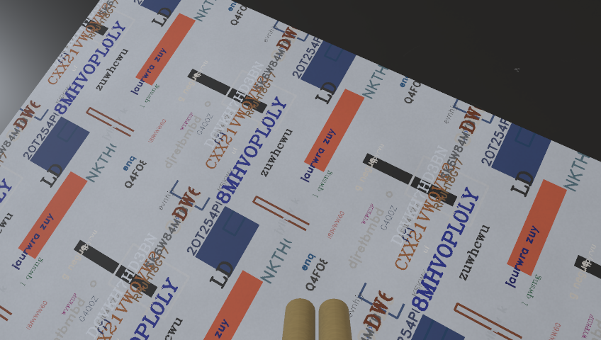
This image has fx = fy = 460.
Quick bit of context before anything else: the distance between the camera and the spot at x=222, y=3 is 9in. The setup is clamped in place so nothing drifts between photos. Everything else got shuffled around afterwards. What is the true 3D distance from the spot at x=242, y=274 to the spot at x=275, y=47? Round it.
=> 4in
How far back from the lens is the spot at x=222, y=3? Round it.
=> 9in
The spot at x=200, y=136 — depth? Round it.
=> 8in
